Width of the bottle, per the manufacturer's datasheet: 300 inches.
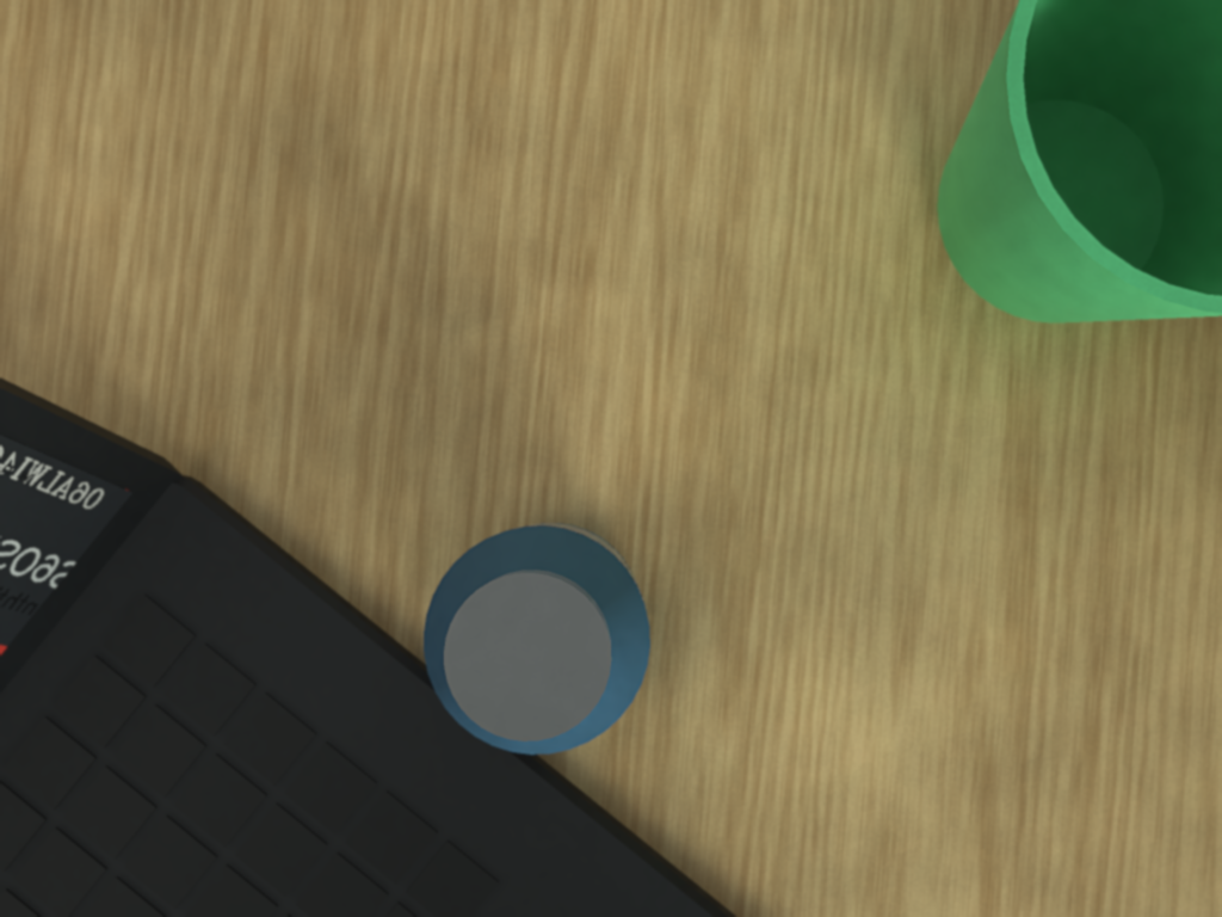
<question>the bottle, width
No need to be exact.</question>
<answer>300 inches can't be right. It looks like about 2 inches.</answer>
